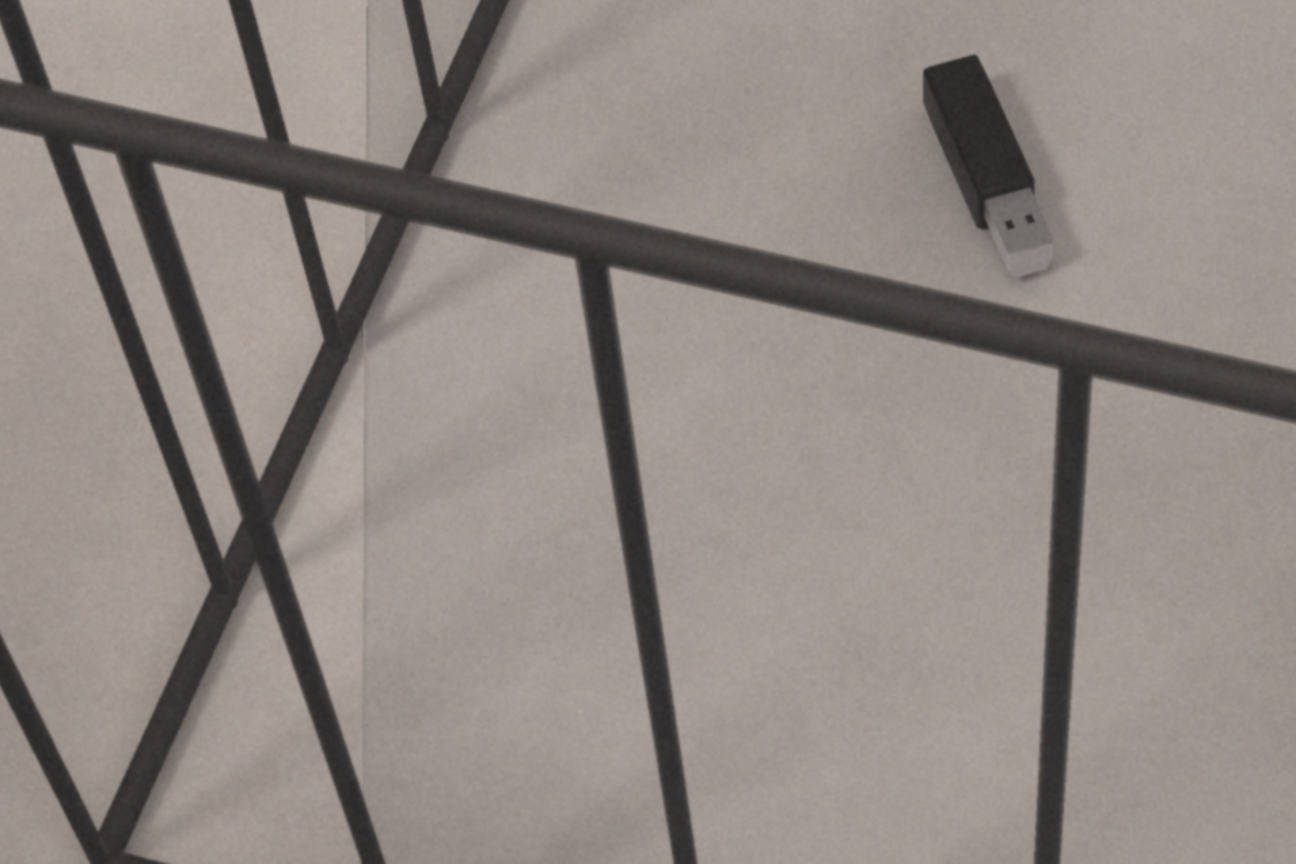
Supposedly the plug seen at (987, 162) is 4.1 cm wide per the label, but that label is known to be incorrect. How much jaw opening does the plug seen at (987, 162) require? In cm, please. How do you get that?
Distance: about 54.5 cm
Edges: (957, 180), (1022, 152)
Size in pixels = sqrt((1022 - 957)^2 + (180 - 152)^2) = 71 px
Focal length: about 3290 px
Physical size = distance * size in pixels / focal length = 54.5 * 71 / 3290 = 1.2 cm
